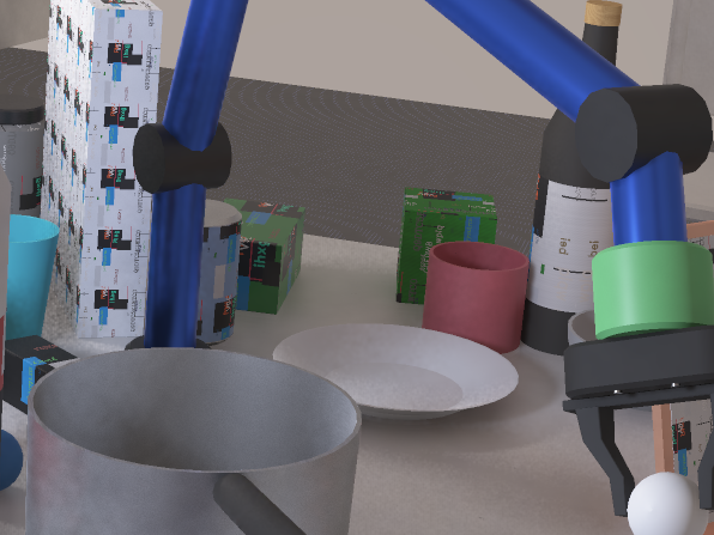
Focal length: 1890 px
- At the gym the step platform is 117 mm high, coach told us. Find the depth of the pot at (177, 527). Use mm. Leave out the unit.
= 1054
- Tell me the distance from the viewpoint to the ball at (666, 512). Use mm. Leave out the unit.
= 996
